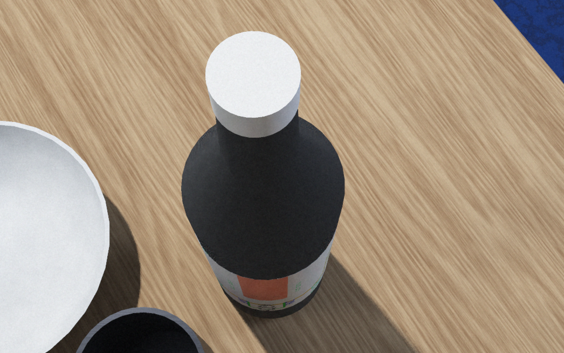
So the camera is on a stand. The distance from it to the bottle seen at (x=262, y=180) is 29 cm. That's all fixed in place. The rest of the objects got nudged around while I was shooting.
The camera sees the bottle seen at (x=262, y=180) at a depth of 29 cm.
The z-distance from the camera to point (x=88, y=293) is 48 cm.
